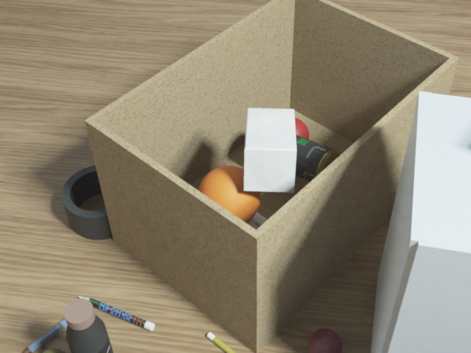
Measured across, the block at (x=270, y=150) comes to 5.6 centimeters.
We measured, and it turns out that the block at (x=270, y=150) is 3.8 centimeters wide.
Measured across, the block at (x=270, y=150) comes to 3.8 centimeters.
